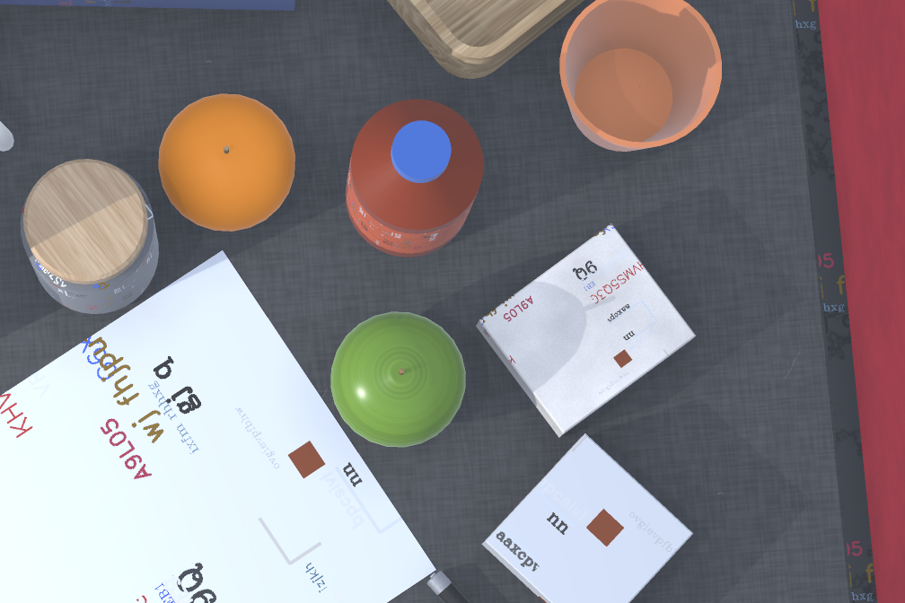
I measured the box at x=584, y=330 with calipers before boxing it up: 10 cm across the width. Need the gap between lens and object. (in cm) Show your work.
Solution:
Actual size = 10.0 cm (given)
Edge pixels: (517, 380), (652, 280)
Size in the image = √((652 - 517)² + (380 - 280)²) = 168 px
Focal length ≈ 3310 px
Distance from the camera = focal length × actual size / size in the image = 3310 × 10.0 / 168 = 197.0 cm
